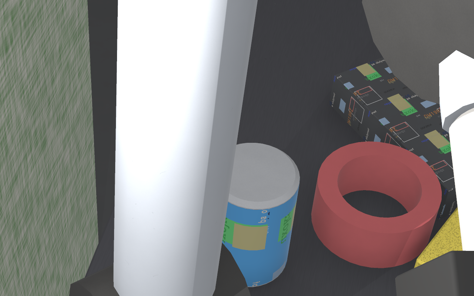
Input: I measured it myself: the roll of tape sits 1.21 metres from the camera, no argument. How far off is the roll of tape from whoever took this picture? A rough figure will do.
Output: Measured from the camera, the roll of tape is 1.21 metres away.
